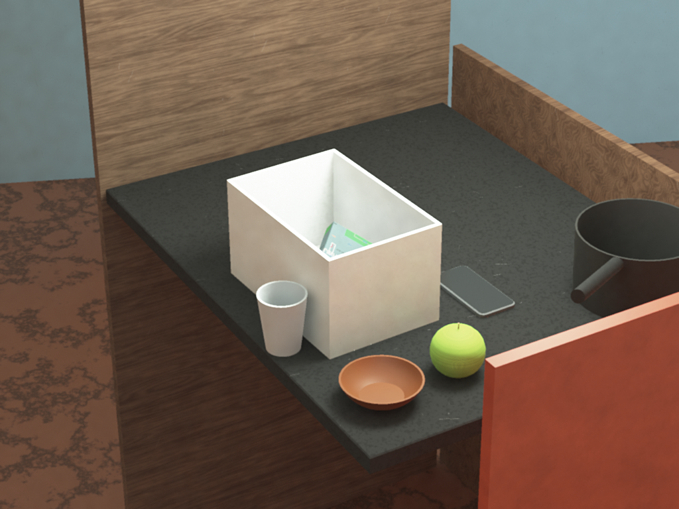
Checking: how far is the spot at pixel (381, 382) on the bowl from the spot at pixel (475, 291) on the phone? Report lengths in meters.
0.29
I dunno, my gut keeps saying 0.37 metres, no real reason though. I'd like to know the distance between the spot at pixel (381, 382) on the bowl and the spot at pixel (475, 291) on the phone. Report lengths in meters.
0.29
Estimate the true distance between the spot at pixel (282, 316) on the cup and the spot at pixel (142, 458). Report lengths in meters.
0.94
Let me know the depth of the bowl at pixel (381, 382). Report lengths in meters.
2.37
